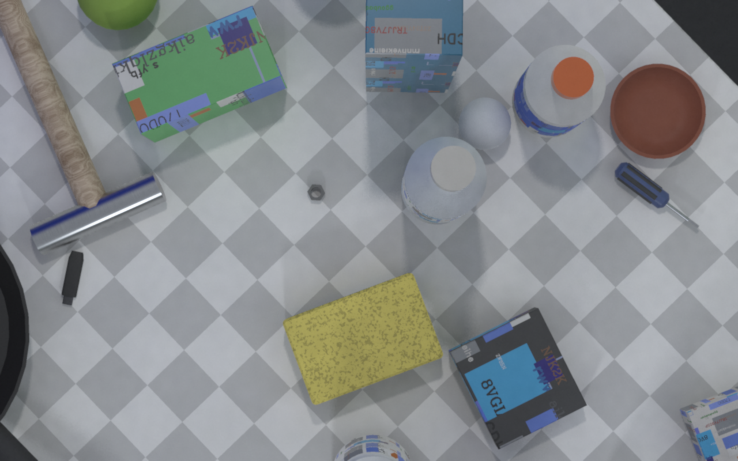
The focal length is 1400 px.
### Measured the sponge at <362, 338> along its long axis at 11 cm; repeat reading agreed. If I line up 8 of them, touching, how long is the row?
88 cm

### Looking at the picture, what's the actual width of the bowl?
7.7 cm

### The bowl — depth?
114.7 cm

